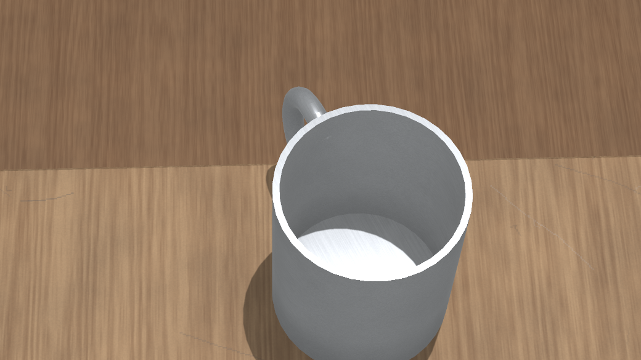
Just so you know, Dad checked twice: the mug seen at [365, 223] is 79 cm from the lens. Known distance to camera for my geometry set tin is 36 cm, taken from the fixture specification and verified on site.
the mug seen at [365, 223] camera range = 79 cm.
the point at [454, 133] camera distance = 178 cm.
